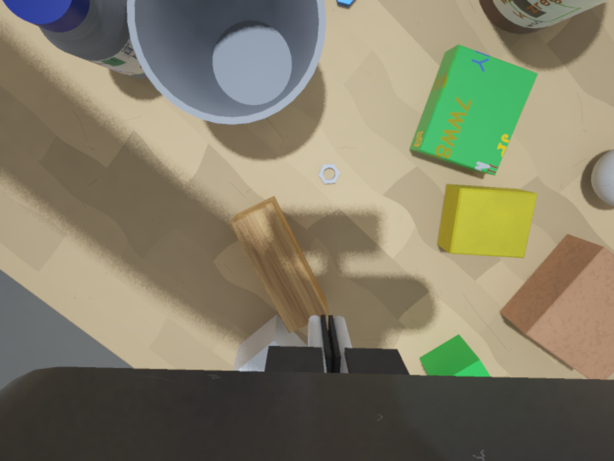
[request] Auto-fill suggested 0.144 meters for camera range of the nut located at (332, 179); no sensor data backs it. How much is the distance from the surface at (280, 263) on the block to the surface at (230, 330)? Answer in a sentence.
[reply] The segment joining the surface at (280, 263) on the block and the surface at (230, 330) has a length of 0.082 meters.
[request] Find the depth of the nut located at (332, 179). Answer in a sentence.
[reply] In camera coordinates, the nut located at (332, 179) has a depth of 0.272 meters.
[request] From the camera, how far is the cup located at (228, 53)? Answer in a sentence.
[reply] Measured from the camera, the cup located at (228, 53) is 0.254 meters away.
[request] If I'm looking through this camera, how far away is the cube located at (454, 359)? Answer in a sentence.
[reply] The z-distance from the camera to the cube located at (454, 359) is 0.289 meters.
